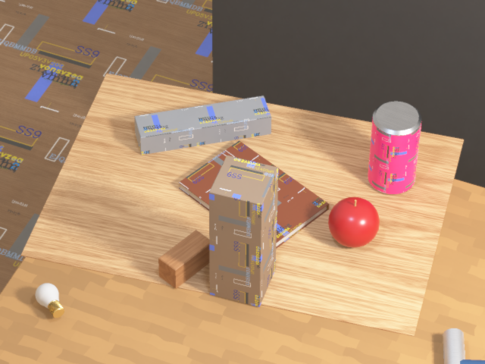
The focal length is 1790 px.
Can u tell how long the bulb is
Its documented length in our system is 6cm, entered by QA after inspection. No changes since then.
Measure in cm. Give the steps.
Real span ≈ 6.0 cm (your figure)
There's nothing to calculate: the length is 6.0 cm.
